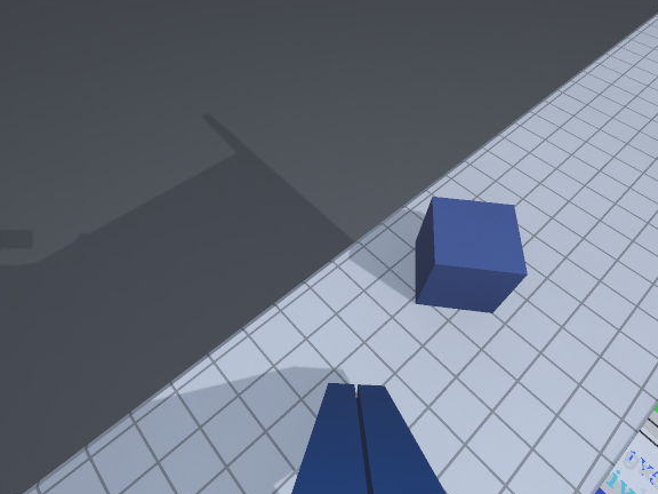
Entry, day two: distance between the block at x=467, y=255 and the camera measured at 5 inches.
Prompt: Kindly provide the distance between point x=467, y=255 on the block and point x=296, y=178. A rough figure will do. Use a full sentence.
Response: The direct distance between point x=467, y=255 on the block and point x=296, y=178 works out to 59 inches.

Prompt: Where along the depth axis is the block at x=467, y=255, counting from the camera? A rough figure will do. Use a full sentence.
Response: Along the camera's viewing axis, the block at x=467, y=255 is 5 inches out.

